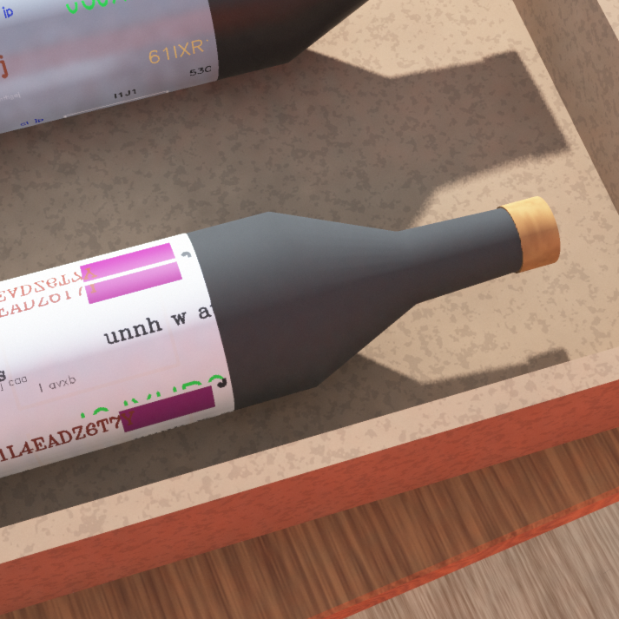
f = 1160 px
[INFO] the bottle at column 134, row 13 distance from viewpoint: 503 mm
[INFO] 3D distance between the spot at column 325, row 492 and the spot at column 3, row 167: 228 mm
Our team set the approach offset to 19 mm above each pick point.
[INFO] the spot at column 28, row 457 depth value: 448 mm
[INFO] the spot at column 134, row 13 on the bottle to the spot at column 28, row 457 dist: 197 mm
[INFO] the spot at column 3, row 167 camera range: 552 mm
